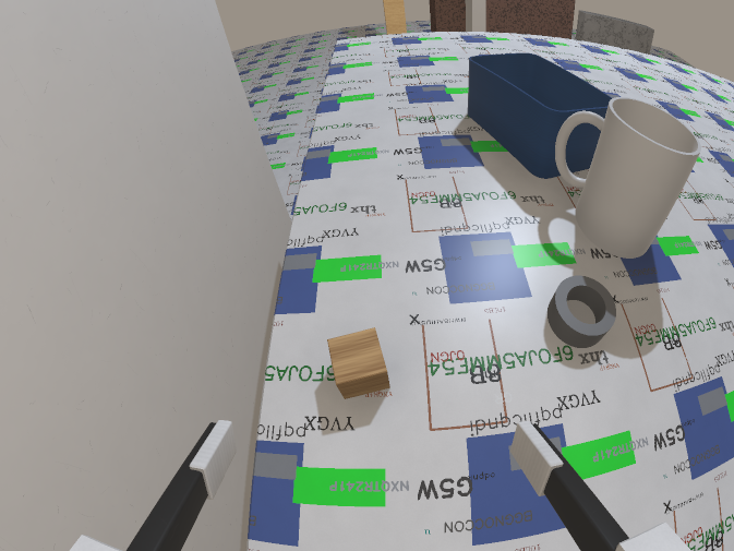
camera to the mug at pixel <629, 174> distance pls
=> 8 inches
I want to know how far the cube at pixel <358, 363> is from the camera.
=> 8 inches
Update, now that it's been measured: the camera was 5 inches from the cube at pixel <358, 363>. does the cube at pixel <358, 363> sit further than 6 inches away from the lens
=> no
